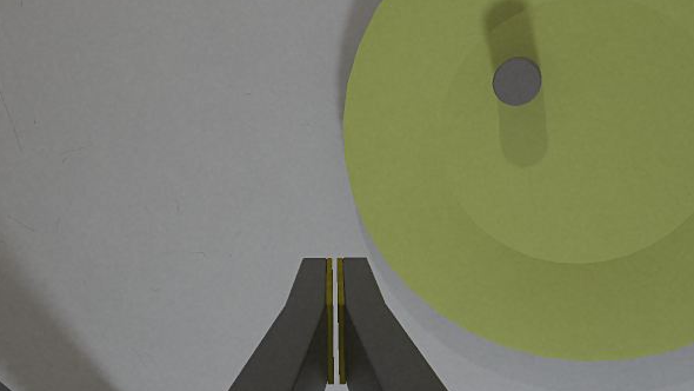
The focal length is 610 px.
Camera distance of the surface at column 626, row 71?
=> It's about 0.276m away.
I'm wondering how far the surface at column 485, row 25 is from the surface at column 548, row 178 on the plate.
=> Roughly 0.079m in a straight line.
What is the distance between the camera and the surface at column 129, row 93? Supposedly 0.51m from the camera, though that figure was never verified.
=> Close to 0.358m.
